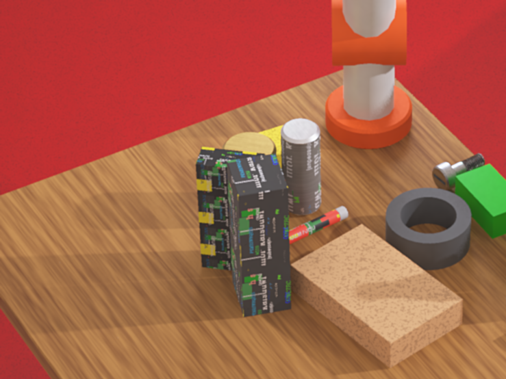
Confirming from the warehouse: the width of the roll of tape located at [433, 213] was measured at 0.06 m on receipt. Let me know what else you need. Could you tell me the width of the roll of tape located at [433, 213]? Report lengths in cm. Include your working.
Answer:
True size = 6.0 cm (your figure)
So the width is 6.0 cm.
